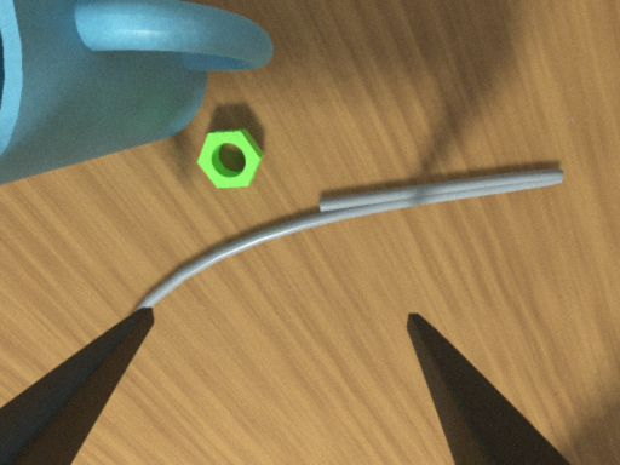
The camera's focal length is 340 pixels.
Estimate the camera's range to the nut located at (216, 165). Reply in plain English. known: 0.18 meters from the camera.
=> Using the given value, 0.18 meters.
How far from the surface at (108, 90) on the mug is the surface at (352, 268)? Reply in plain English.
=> 0.16 meters
